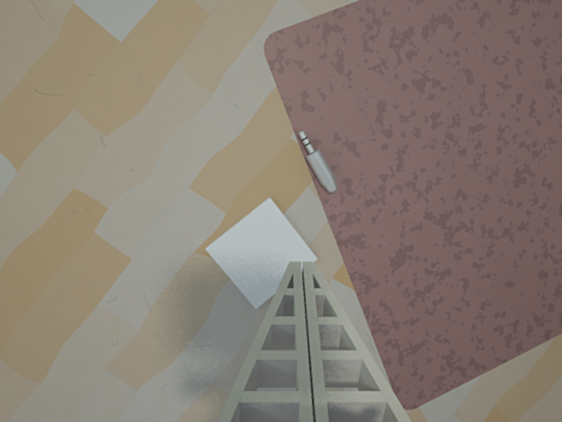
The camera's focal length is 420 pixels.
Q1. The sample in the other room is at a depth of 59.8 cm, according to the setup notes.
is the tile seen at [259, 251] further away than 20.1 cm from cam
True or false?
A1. true

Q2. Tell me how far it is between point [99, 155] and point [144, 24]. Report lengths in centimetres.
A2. 7.4 cm

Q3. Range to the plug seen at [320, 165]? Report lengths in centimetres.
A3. 23.9 cm

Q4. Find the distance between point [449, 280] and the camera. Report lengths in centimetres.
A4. 27.3 cm

